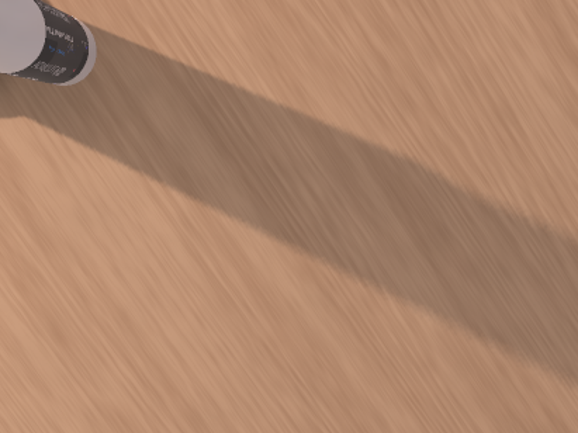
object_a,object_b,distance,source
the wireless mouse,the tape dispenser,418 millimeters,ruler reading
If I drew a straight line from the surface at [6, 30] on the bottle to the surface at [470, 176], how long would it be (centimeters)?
28.4 cm.
